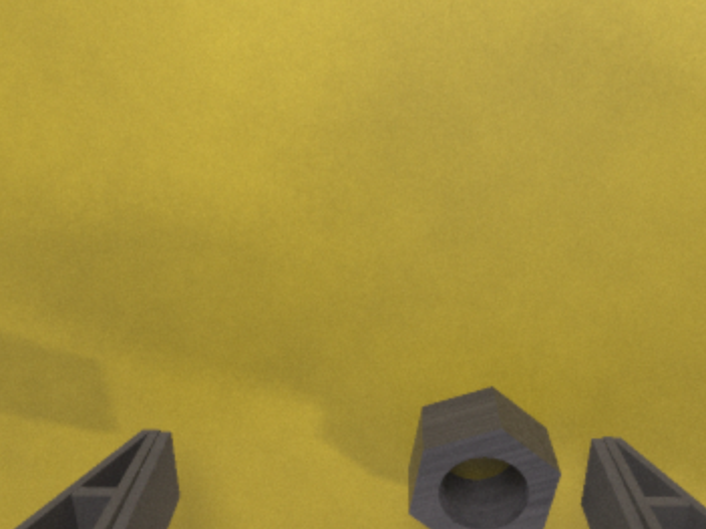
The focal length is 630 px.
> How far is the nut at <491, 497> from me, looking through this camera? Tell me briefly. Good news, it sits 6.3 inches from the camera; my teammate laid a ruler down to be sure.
From what you told me, 6.3 inches.
